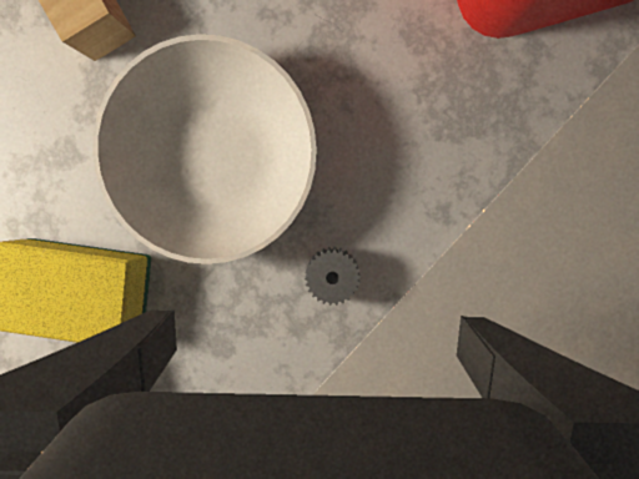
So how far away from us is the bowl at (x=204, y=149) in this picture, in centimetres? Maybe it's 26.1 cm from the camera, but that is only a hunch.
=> Approx. 27.2 cm
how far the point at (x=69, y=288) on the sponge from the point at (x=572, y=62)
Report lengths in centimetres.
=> Approx. 34.9 cm
